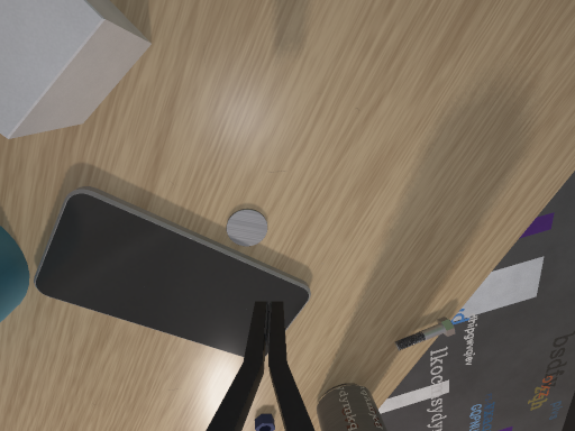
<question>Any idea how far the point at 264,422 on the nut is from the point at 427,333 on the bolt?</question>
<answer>15.9 centimetres</answer>
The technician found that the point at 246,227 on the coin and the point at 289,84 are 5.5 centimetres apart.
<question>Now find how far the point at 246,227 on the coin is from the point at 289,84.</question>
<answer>5.5 centimetres</answer>
